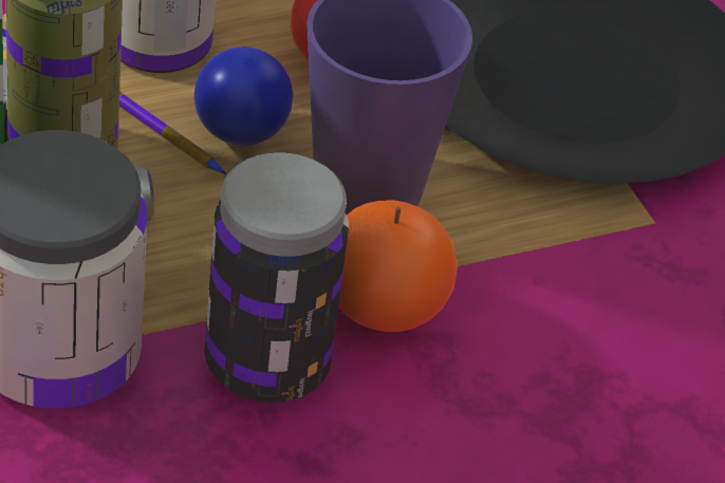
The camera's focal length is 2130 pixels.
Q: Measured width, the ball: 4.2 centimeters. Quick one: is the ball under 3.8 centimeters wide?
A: no
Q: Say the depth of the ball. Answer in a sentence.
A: It's 91.4 centimeters away.
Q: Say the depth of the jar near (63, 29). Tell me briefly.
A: Depth: 86.1 centimeters.
